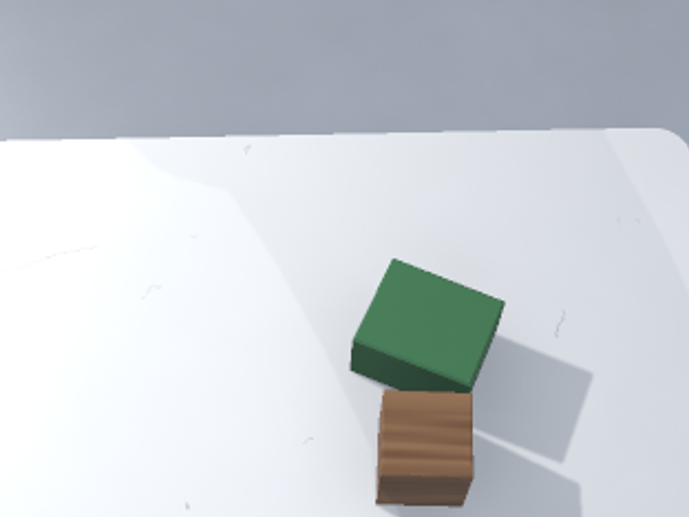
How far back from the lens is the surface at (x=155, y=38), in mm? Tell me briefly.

It's 459mm away.

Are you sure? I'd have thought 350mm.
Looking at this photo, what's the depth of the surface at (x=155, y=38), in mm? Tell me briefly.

It's roughly 459mm from the lens.

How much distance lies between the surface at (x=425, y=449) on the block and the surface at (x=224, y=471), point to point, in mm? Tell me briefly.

Estimated: 68mm.

